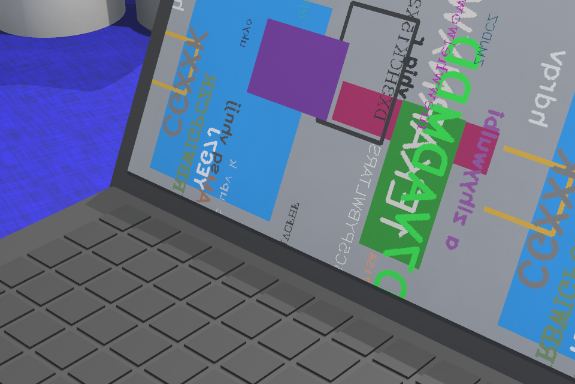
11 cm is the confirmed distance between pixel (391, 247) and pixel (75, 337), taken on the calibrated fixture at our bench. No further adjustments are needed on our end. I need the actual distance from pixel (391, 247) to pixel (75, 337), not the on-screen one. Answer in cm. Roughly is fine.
11 cm
